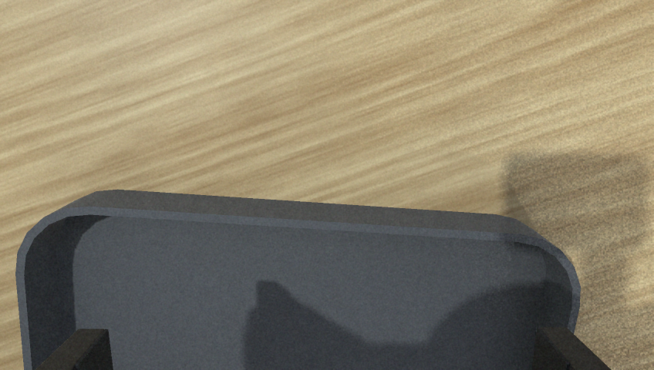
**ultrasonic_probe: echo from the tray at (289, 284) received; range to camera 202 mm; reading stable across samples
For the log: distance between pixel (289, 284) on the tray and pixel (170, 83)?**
It comes to 96 mm.

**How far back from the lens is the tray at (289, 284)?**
Depth: 202 mm.

